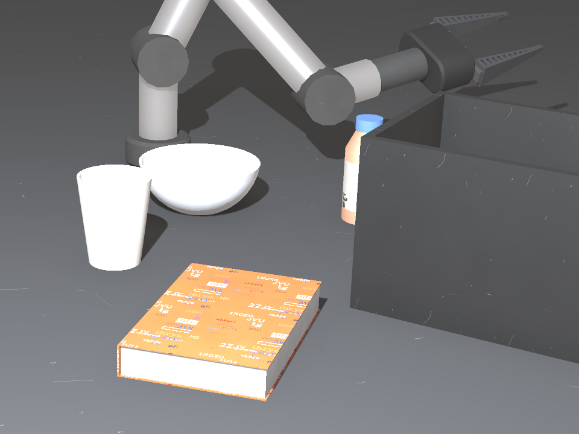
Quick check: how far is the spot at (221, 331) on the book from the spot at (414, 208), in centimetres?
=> 21.2 cm.
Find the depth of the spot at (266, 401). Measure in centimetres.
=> 104.6 cm.
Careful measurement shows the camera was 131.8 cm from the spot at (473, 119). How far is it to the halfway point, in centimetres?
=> 65.9 cm.
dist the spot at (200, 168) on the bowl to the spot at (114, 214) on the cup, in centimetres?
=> 27.4 cm.
